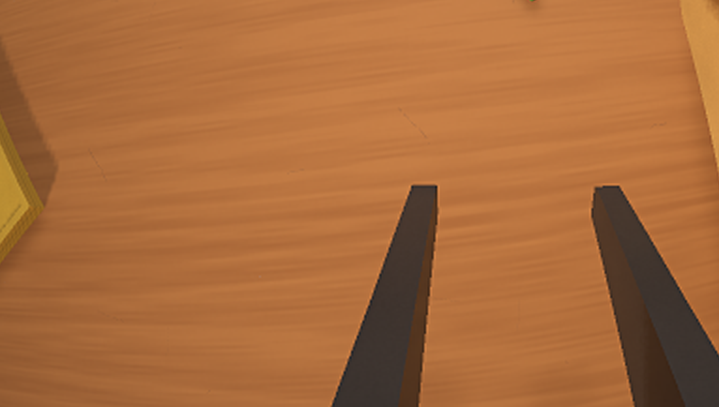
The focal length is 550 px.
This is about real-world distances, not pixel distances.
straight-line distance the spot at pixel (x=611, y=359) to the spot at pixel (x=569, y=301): 33 millimeters
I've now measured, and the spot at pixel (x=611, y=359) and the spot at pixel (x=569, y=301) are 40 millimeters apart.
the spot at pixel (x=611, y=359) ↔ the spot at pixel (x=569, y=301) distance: 40 millimeters
